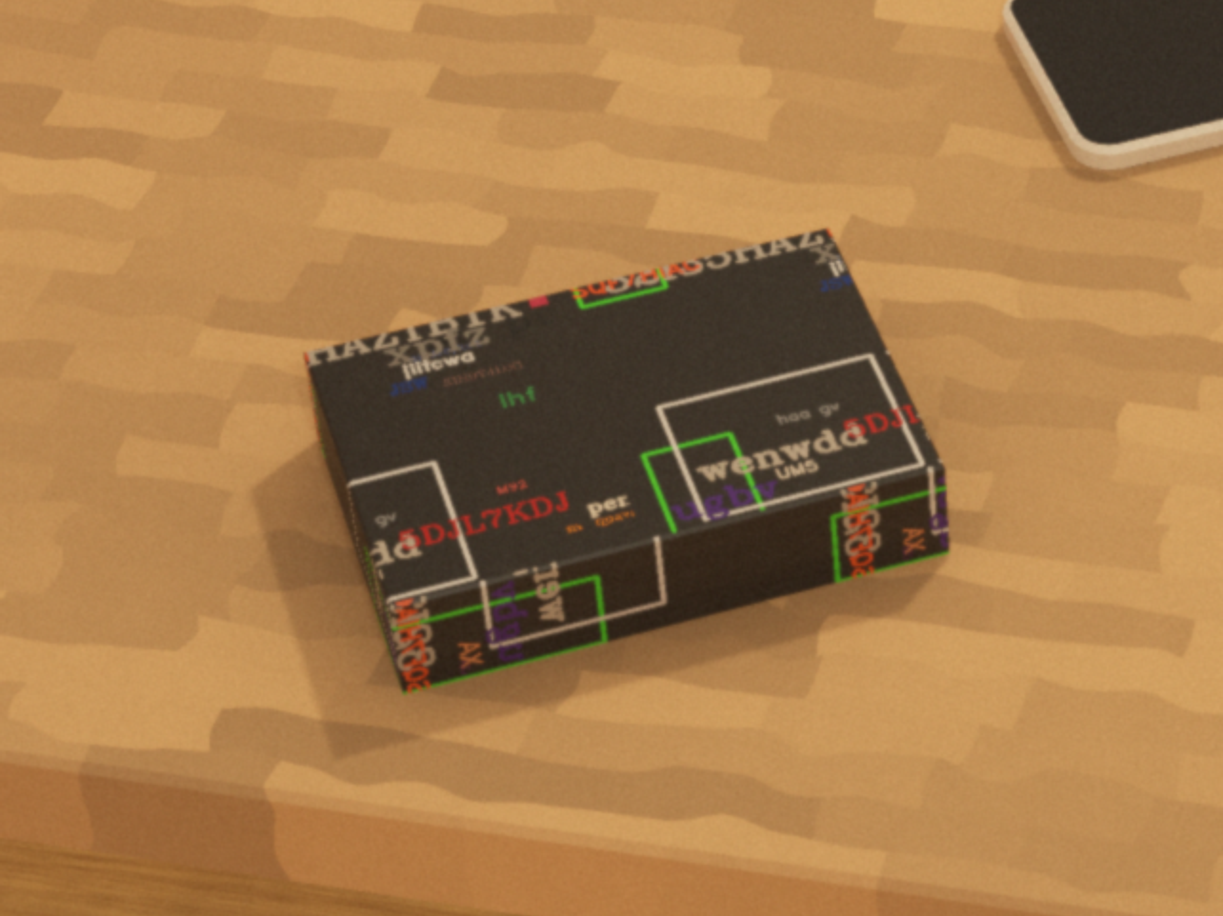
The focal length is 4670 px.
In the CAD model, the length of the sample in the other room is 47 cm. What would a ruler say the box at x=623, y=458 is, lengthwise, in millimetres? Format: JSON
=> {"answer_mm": 133}
